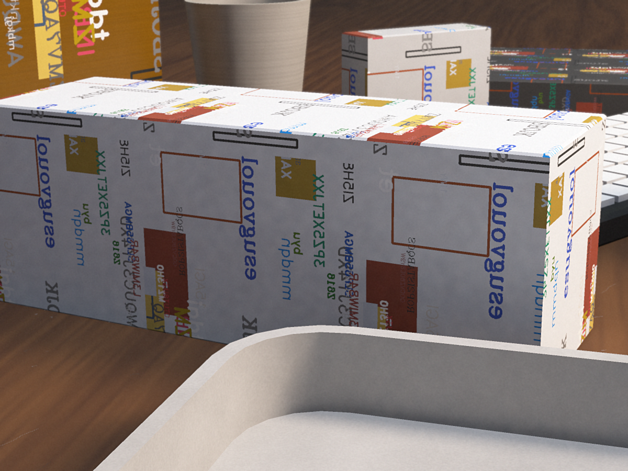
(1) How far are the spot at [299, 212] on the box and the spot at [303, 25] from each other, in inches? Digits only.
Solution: 10.2
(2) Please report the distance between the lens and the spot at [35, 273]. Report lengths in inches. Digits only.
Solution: 16.3
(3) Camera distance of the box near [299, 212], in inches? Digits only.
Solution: 14
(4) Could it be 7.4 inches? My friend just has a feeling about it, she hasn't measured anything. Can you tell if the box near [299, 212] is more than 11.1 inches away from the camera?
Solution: yes
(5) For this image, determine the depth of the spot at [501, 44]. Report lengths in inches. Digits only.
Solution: 45.4
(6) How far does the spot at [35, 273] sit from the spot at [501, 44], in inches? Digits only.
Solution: 32.4
